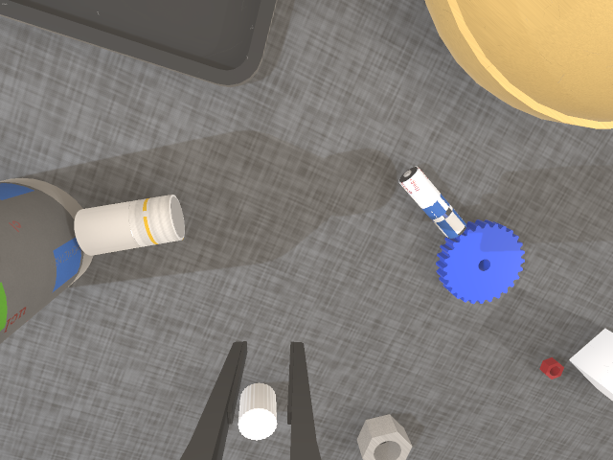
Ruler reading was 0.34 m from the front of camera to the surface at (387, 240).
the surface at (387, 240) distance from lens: 0.34 m
